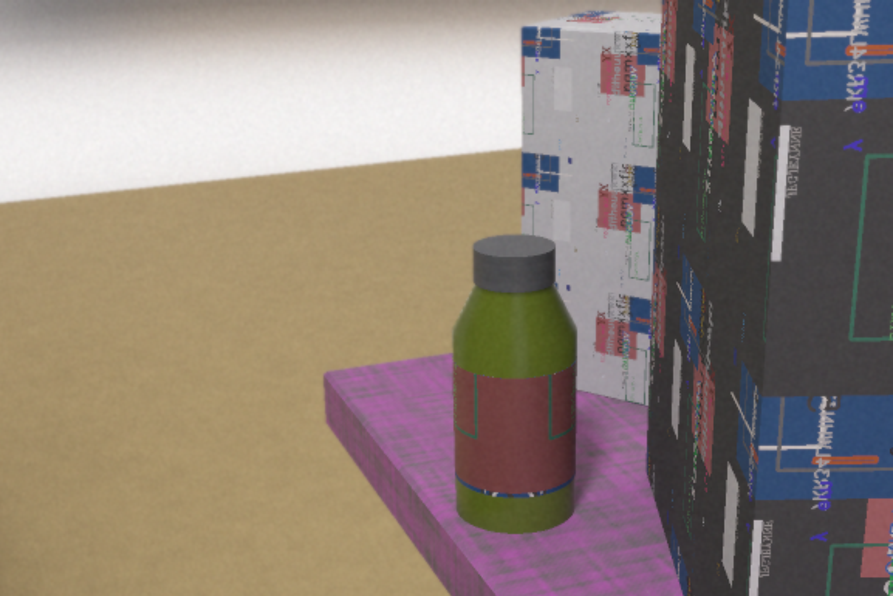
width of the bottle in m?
Maybe 0.045 metres.
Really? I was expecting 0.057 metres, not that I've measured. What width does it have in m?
Maybe 0.045 metres.
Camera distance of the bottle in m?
Roughly 0.488 metres from the viewpoint.
